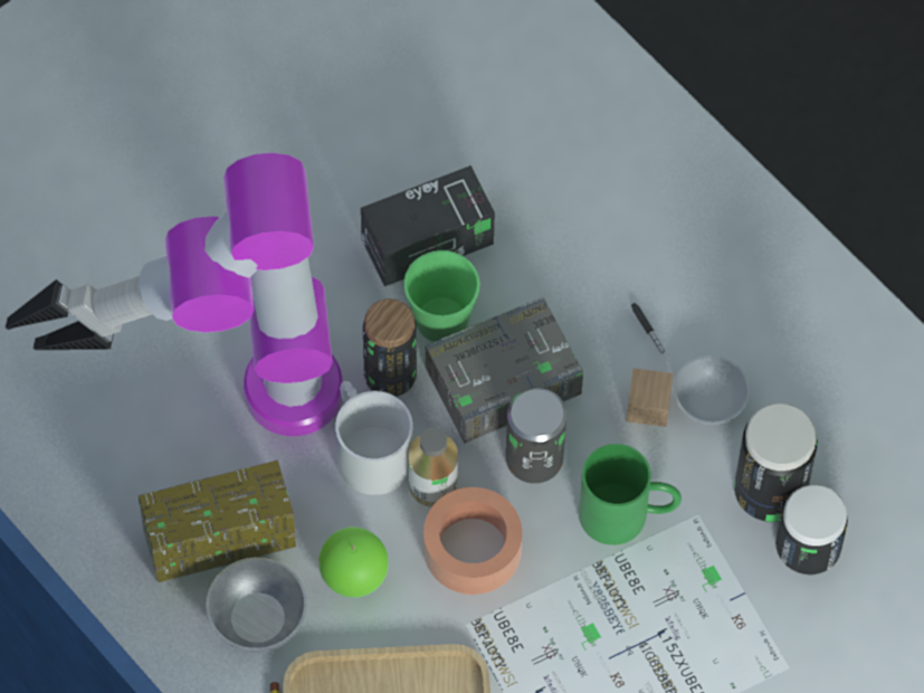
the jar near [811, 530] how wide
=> 7 cm
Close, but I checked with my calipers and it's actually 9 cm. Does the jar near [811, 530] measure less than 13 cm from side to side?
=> yes
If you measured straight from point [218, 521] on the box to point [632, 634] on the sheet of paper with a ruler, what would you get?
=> 60 cm
